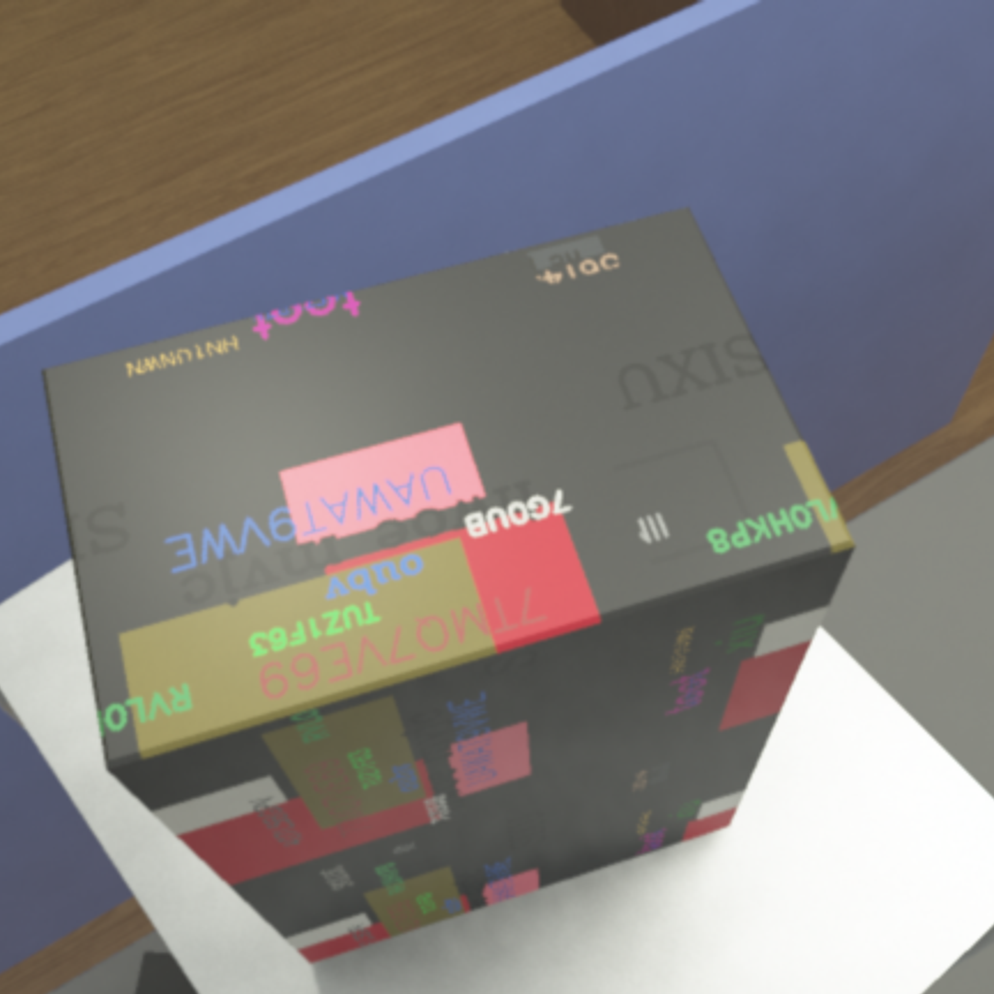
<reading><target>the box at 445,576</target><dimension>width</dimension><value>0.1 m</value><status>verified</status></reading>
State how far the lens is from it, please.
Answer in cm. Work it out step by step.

Physical span = 10.0 cm (your figure)
Edge pixels: (92, 687), (831, 501)
Span in the image = √((831 − 92)² + (687 − 501)²) = 762 px
Focal length ≈ 1250 px
Depth = focal length × physical span ÷ span in the image = 1250 × 10.0 ÷ 762 = 16.4 cm
